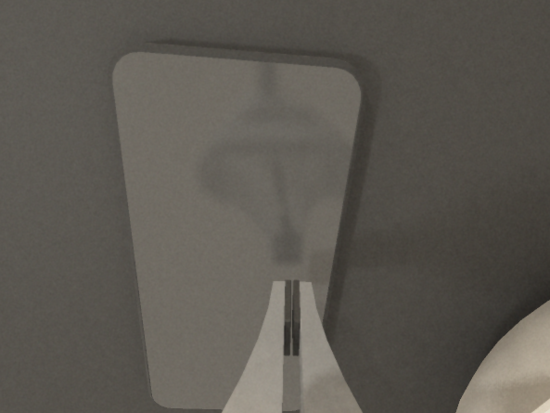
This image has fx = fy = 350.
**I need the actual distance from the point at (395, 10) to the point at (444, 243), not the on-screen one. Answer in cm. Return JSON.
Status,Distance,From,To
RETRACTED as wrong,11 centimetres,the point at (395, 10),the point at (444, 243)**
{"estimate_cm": 8.1}

